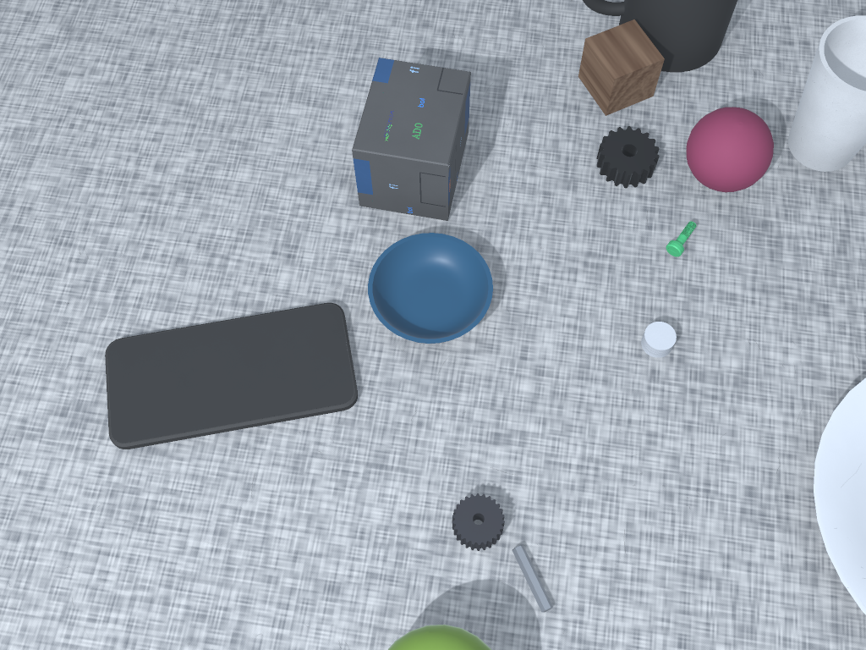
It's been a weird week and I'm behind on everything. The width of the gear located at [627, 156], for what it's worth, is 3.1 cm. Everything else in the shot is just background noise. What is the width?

3.1 cm.

